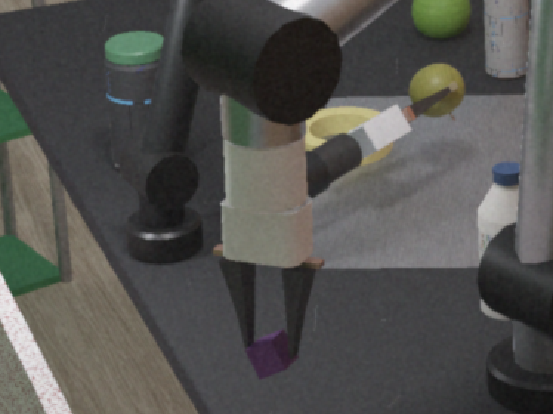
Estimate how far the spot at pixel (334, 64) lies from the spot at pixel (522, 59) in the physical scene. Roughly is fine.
1 meter.
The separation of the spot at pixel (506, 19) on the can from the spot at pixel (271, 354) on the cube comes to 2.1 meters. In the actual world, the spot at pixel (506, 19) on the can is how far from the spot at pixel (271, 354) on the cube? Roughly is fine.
2.1 meters.
